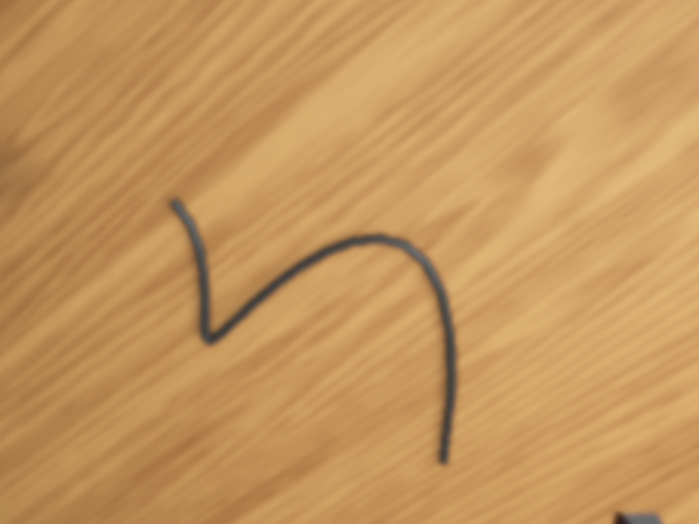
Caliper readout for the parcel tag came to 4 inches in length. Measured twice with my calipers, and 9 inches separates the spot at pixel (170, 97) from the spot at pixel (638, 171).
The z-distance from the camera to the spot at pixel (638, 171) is 15 inches.
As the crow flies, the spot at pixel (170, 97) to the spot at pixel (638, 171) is 9 inches.
